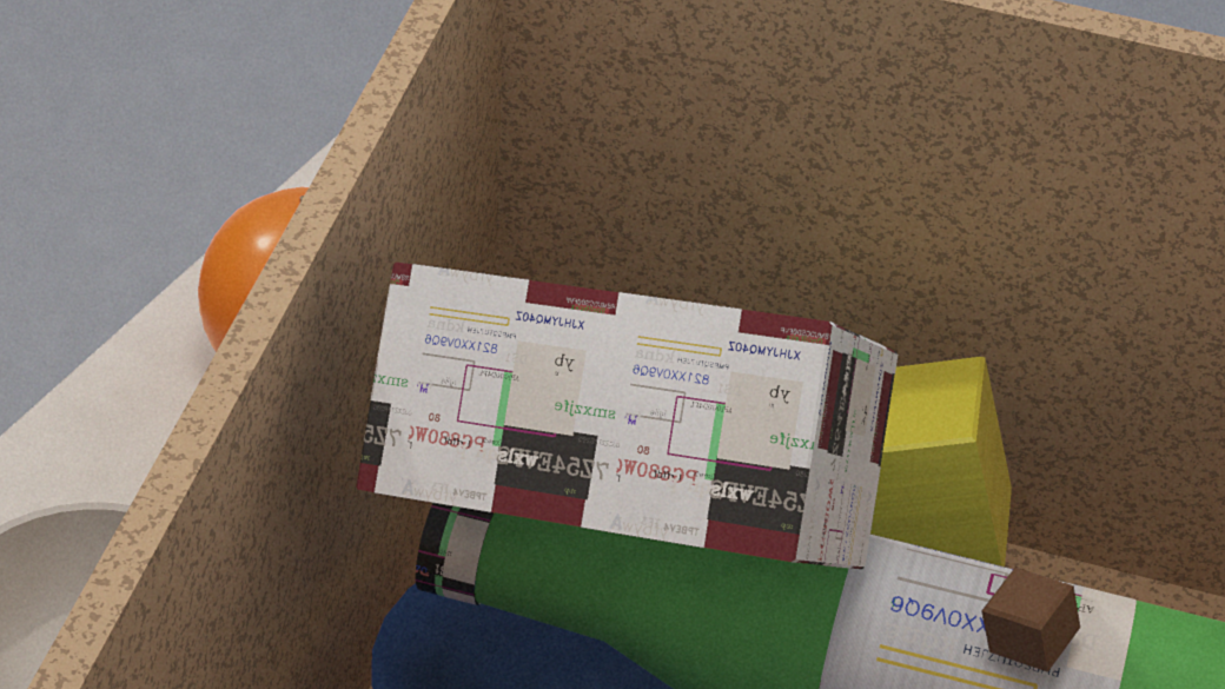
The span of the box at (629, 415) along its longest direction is 13.2 centimetres.
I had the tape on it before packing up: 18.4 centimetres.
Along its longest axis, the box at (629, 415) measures 18.4 centimetres.
